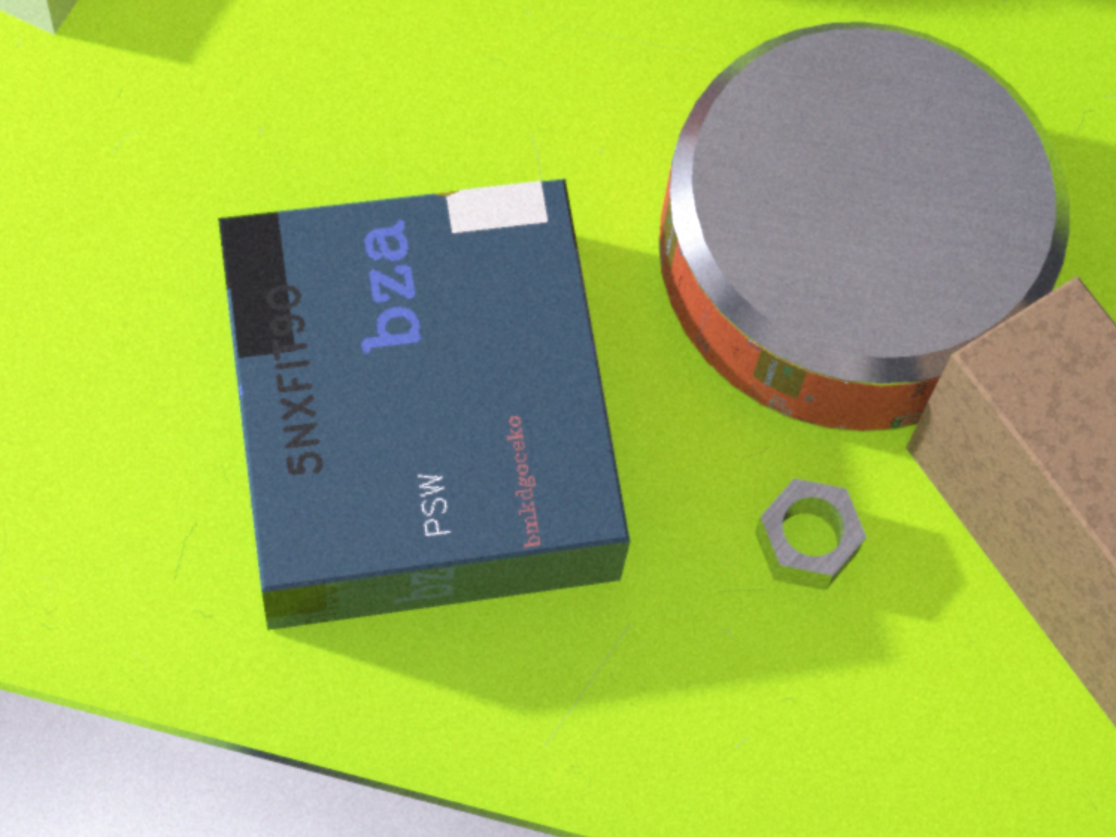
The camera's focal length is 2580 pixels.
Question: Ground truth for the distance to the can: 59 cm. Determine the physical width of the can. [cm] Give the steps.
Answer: Depth = 59.0 cm (from the question)
Opposite edges: (705, 360), (996, 73)
Apparent span = sqrt((996 - 705)^2 + (360 - 73)^2) = 409 px
Actual span = depth * apparent span / focal length = 59.0 * 409 / 2580 = 9.4 cm
